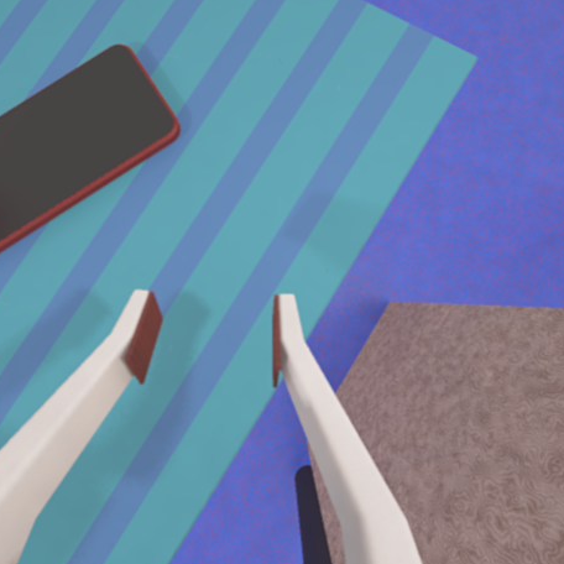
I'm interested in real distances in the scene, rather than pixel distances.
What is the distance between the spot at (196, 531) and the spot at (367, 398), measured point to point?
About 75.9 cm
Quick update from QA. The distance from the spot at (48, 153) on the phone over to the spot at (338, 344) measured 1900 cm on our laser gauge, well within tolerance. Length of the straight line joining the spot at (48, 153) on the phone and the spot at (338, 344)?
I think there's been a mix-up: it looks like 99.3 cm, not 1900 cm.
